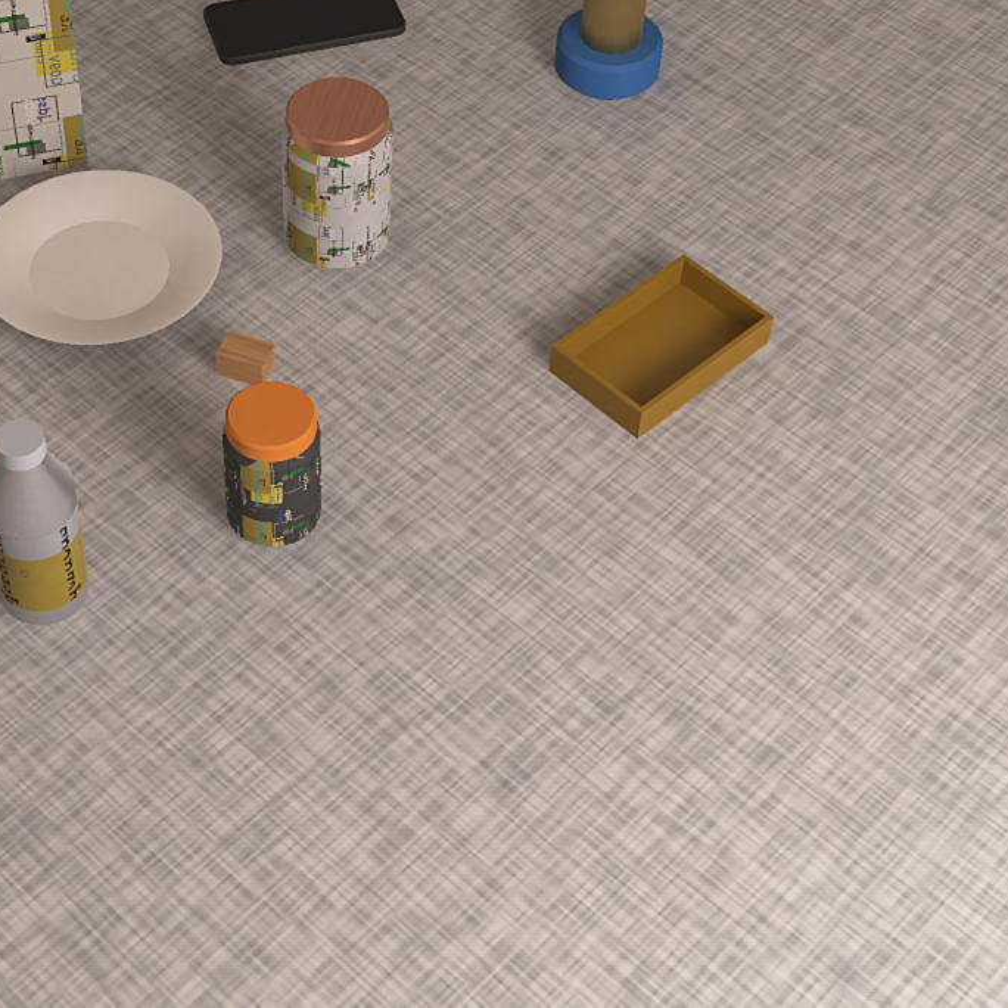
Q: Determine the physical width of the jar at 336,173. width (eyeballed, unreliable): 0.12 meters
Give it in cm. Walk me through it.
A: Distance ~ 148.0 cm
Edges: (283, 172), (391, 172)
Size in pixels = 391 - 283 = 108 px
Focal length ~ 2080 px
Actual size = distance * size in pixels / focal length = 148.0 * 108 / 2080 = 7.7 cm
